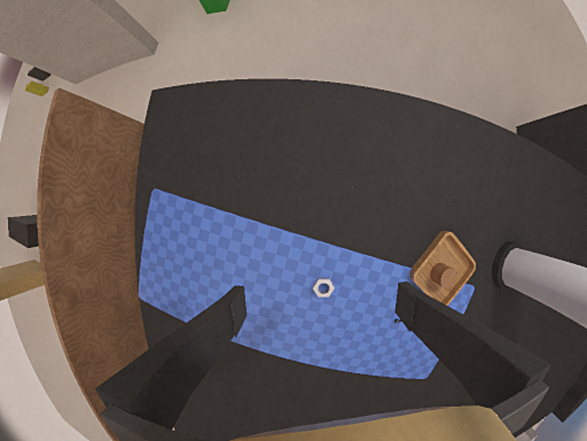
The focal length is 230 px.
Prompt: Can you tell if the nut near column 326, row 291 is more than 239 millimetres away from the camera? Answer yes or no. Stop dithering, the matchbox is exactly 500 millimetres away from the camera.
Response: yes

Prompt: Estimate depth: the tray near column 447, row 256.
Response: 299 millimetres

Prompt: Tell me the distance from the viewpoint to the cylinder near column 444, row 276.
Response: 269 millimetres

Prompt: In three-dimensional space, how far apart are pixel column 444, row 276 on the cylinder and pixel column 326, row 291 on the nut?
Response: 173 millimetres

